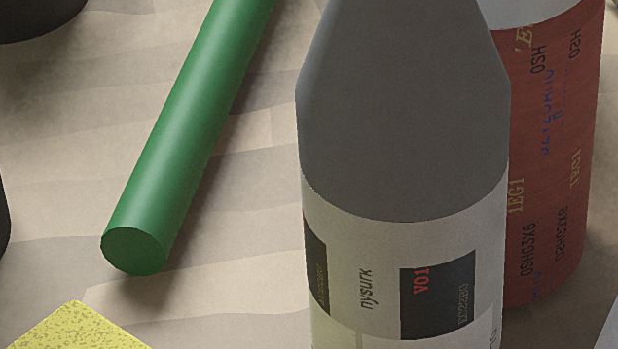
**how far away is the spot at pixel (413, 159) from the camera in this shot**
16.6 inches.

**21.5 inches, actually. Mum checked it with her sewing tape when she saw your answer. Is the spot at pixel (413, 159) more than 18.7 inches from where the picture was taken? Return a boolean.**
True

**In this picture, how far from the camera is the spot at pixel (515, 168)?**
26.5 inches.

